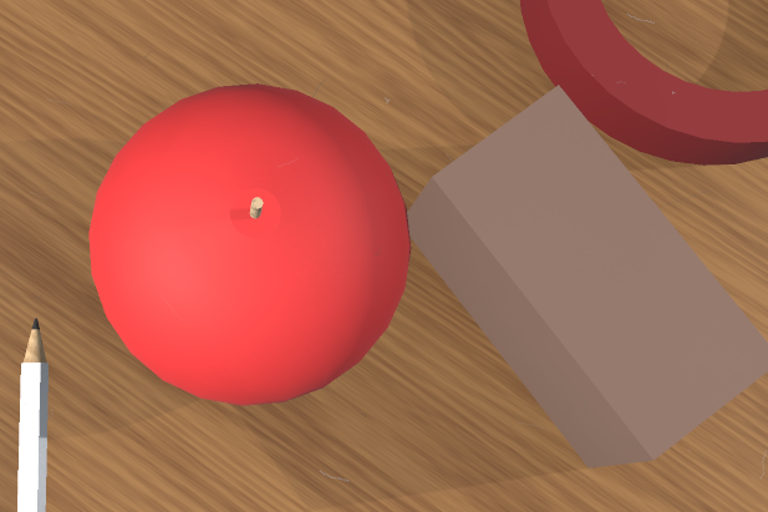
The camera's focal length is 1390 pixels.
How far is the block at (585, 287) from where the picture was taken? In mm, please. 326
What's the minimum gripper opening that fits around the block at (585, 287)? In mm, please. 83
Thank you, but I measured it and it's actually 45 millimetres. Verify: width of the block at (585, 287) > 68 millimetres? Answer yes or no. No
